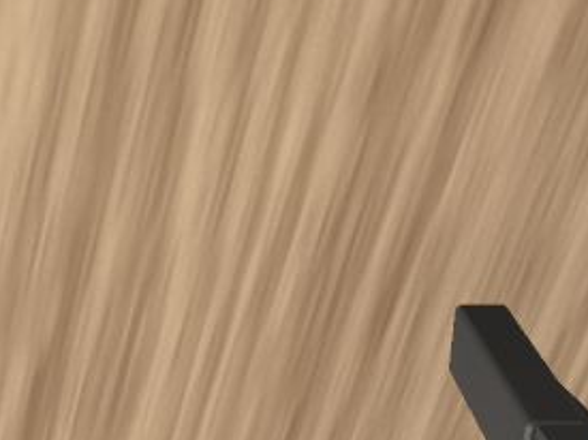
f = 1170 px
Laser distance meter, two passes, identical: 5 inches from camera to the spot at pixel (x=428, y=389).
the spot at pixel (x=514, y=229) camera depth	5 inches.
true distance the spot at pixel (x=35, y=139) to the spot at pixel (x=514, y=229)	2 inches.
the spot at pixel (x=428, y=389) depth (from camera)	5 inches.
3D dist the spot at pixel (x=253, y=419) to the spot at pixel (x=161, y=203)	1 inch.
